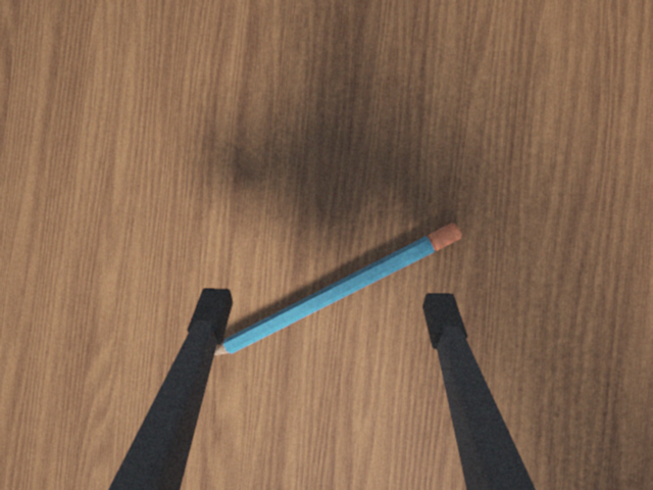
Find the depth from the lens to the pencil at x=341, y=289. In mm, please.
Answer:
approx. 162 mm
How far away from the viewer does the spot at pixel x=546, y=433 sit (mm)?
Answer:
approx. 150 mm
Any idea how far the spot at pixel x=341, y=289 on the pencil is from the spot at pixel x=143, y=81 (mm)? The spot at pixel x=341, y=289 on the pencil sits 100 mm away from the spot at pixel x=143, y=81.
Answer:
100 mm
